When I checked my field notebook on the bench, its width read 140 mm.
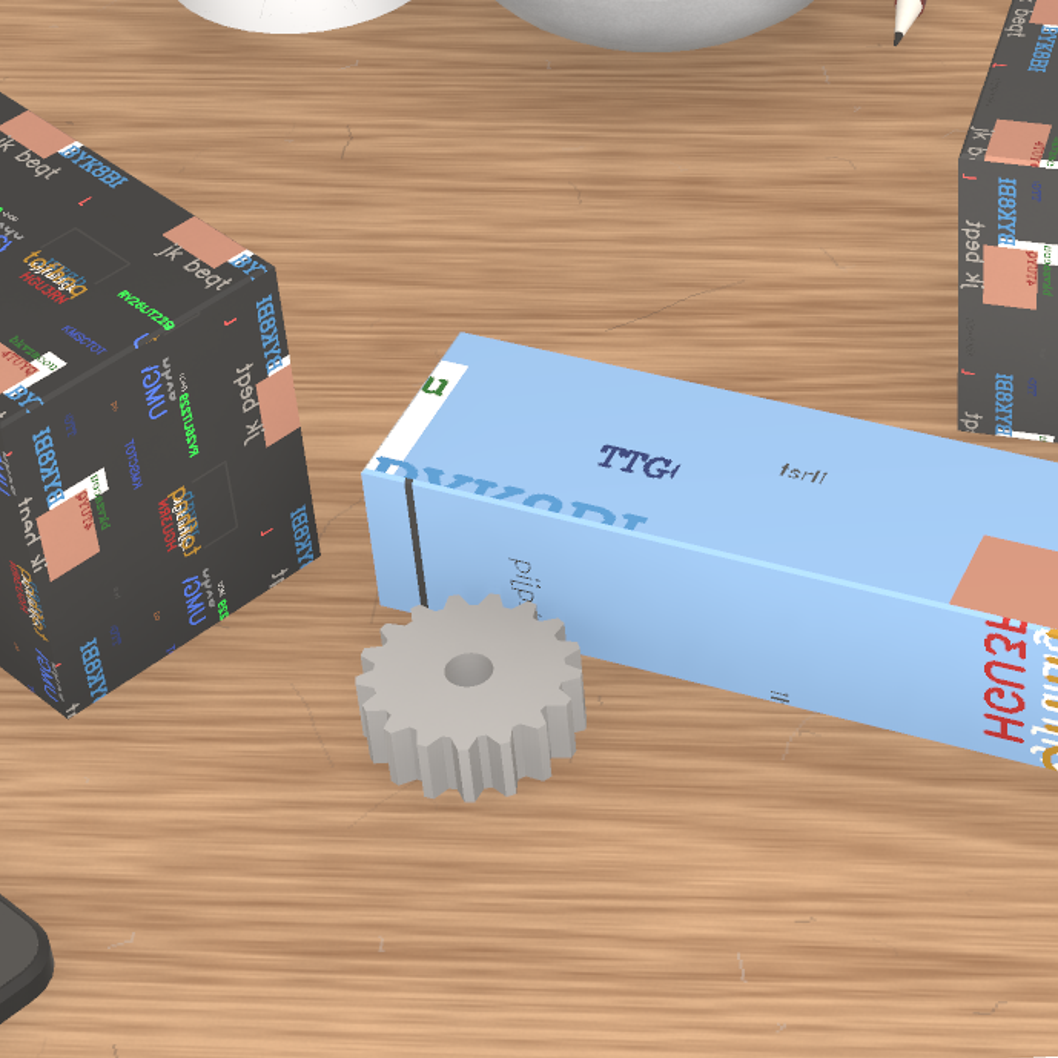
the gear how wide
Around 45 mm.
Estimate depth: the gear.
Around 730 mm.
